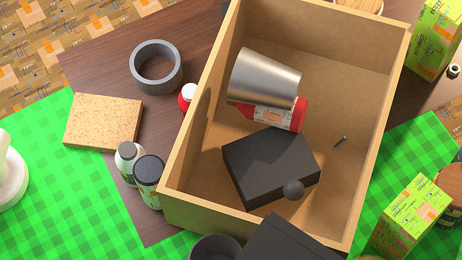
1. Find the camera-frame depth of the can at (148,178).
118 cm
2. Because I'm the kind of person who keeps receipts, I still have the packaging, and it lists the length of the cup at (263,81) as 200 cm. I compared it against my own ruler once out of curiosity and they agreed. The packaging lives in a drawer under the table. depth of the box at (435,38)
126.2 cm
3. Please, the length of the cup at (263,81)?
It looks closer to 10.7 cm, so I'd double-check that 200 cm.
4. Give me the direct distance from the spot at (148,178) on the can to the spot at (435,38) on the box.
53 cm
